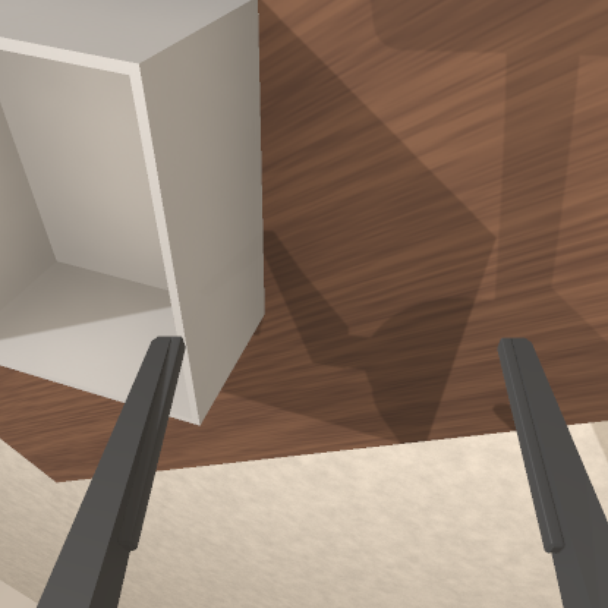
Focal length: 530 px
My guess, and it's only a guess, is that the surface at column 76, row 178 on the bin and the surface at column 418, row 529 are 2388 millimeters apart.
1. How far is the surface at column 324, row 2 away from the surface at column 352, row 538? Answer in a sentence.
The segment joining the surface at column 324, row 2 and the surface at column 352, row 538 has a length of 2016 millimeters.
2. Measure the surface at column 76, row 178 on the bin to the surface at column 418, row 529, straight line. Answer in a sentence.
The straight-line distance between the surface at column 76, row 178 on the bin and the surface at column 418, row 529 is 1787 millimeters.
